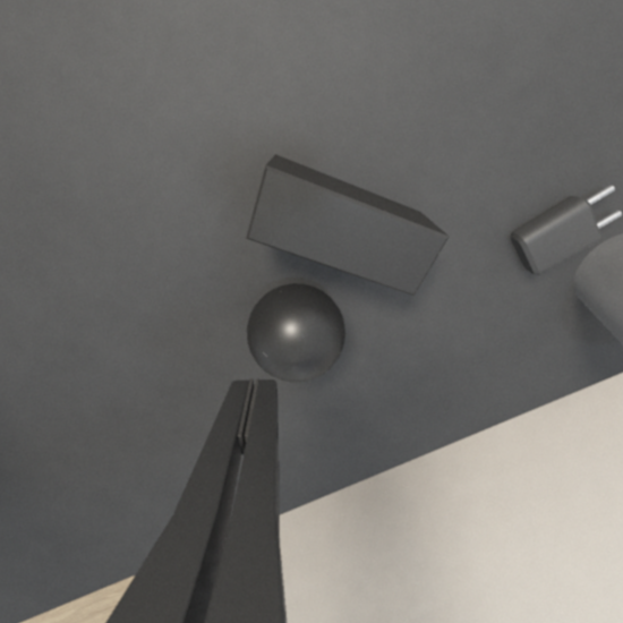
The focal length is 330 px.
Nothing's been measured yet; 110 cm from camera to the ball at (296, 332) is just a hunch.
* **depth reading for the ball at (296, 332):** 19 cm
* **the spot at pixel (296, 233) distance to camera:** 16.7 cm
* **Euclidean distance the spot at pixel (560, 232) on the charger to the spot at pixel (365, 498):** 69.9 cm
